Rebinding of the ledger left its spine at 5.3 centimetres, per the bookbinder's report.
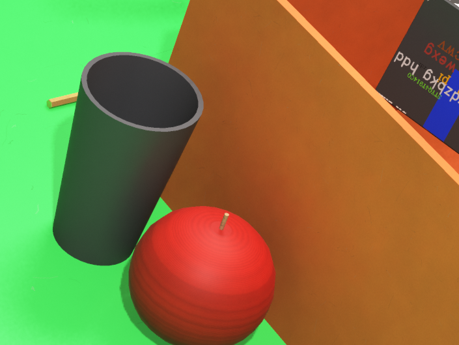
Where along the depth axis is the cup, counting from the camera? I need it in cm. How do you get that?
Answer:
True span ≈ 5.9 cm
Edges: (70, 135), (166, 183)
Span in pixels = √((166 - 70)² + (183 - 135)²) = 107 px
Focal length ≈ 2090 px
Depth = focal length · true span / span in pixels = 2090 · 5.9 / 107 = 115.2 cm
